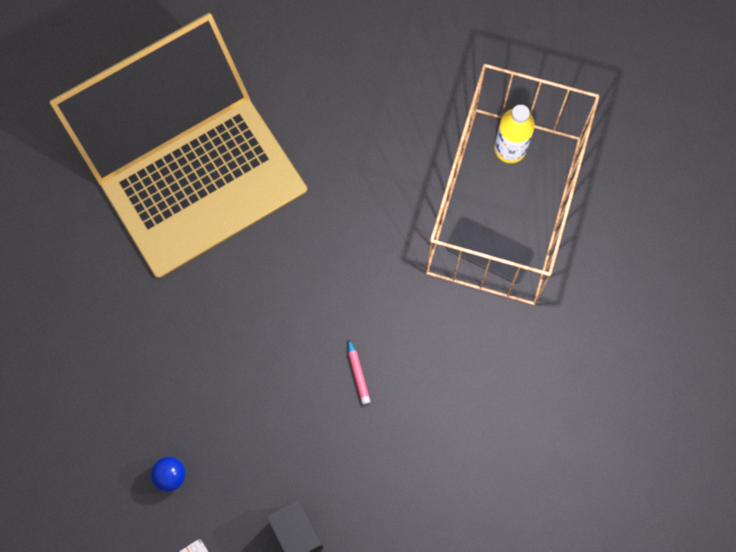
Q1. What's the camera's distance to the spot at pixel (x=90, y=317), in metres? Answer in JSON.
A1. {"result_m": 2.2}

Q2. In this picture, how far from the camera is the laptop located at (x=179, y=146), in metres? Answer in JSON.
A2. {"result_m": 2.3}

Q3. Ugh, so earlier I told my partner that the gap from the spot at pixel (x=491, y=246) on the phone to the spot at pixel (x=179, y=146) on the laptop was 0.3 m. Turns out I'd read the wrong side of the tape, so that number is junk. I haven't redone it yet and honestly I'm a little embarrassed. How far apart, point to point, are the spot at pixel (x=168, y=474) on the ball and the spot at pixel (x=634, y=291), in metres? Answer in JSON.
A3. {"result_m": 0.9}

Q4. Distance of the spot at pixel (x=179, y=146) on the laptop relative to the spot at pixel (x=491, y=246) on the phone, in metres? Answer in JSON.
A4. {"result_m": 0.6}

